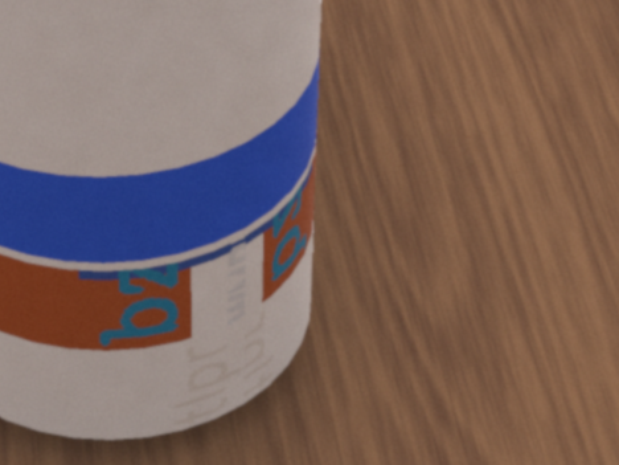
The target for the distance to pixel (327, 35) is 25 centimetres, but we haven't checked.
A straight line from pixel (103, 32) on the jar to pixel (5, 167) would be 3.4 centimetres long.
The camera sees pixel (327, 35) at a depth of 53.8 centimetres.
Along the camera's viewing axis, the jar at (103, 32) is 38 centimetres out.
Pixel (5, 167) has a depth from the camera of 40.1 centimetres.
